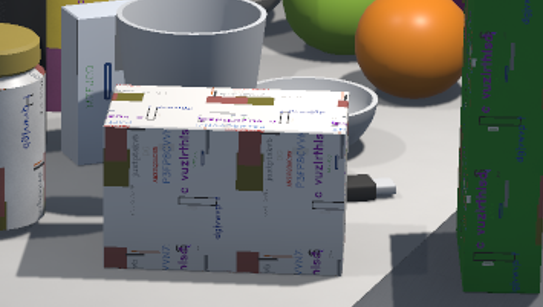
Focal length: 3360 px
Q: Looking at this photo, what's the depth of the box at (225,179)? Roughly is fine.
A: 6 feet.
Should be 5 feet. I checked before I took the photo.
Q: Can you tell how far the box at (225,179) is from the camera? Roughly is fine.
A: 5 feet.
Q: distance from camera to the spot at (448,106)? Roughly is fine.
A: 6 feet.
